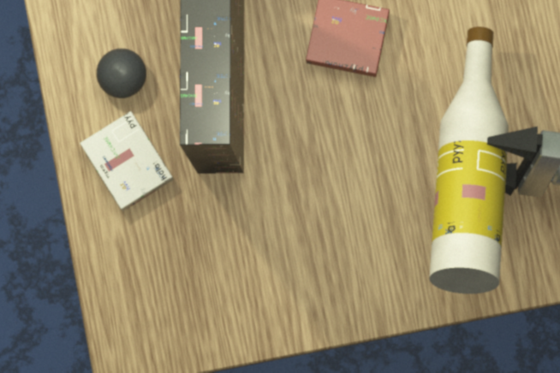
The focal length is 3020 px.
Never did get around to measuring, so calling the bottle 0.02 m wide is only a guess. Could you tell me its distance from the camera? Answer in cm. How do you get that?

Real size ≈ 7.6 cm
Opposite edges: (437, 157), (506, 162)
Size in pixels = √((506 − 437)² + (162 − 157)²) = 69 px
Depth = focal length × real size ÷ size in pixels = 3020 × 7.6 ÷ 69 = 332.6 cm
